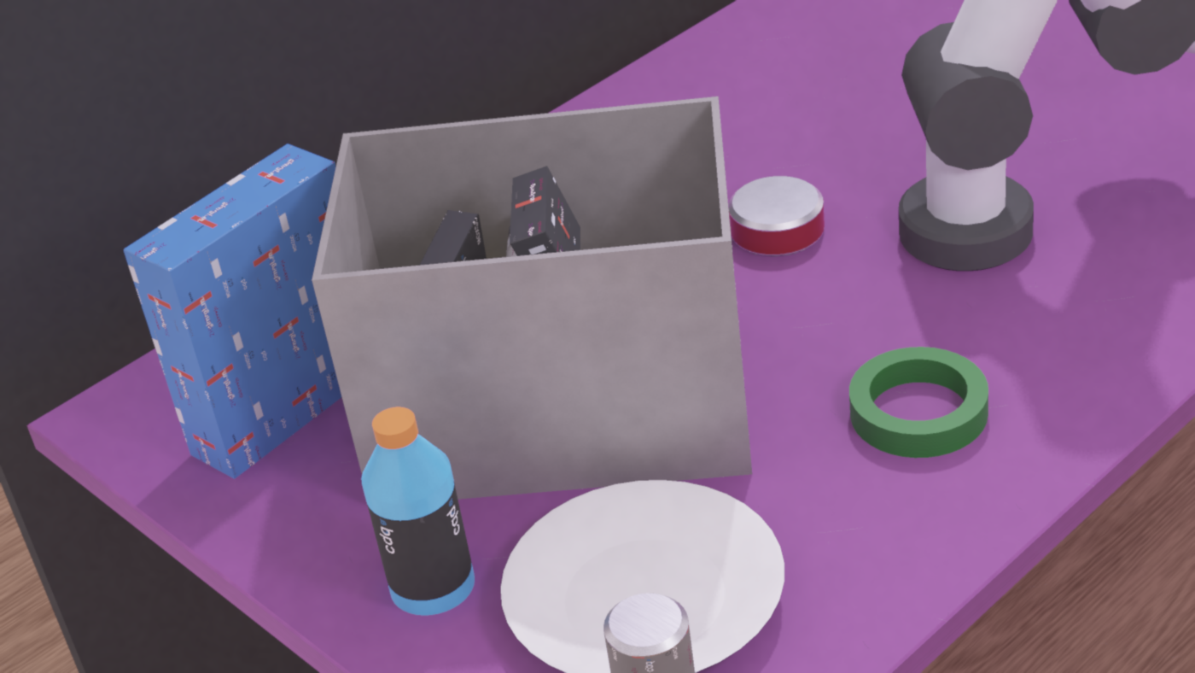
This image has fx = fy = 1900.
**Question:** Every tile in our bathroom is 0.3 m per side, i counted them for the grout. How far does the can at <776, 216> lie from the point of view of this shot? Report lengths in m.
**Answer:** 1.68 m.

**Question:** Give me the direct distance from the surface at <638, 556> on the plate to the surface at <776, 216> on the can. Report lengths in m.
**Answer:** 0.41 m.

